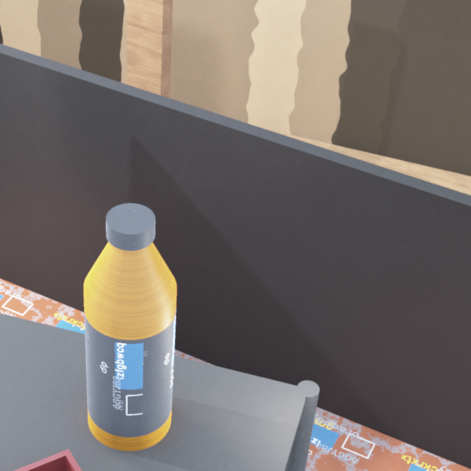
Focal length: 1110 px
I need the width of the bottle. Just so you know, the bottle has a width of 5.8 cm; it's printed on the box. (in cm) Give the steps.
Physical span ≈ 5.8 cm, as given
So the width is 5.8 cm.
